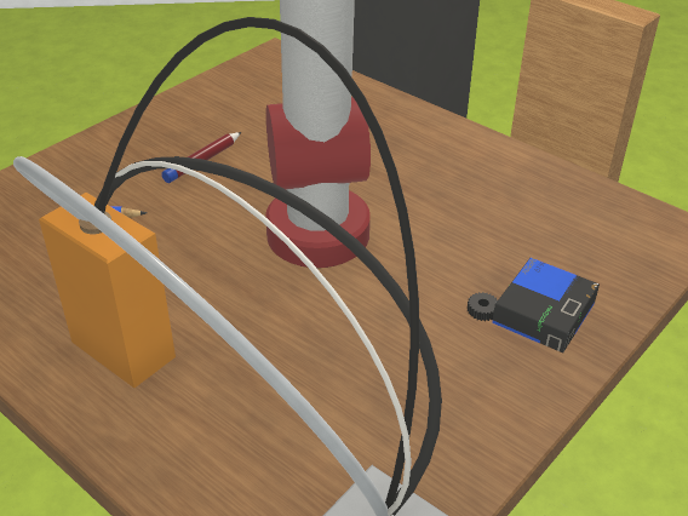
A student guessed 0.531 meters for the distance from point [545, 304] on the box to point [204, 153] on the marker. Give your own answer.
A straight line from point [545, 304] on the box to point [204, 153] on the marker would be 0.462 meters long.
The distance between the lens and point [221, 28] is 0.572 meters.
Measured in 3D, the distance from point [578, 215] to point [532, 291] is 0.182 meters.
